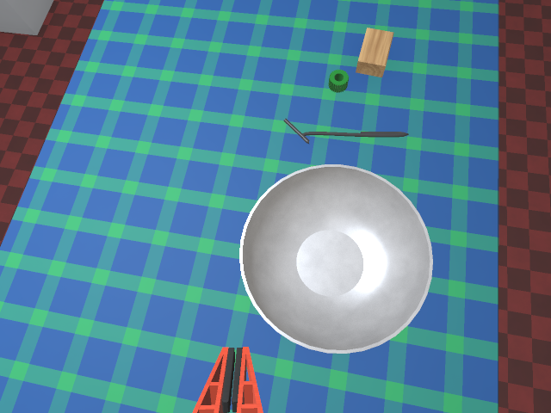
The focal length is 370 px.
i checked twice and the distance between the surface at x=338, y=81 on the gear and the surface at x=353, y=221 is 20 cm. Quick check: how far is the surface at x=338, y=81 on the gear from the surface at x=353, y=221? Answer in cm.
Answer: 20
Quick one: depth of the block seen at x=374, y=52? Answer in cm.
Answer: 51.4
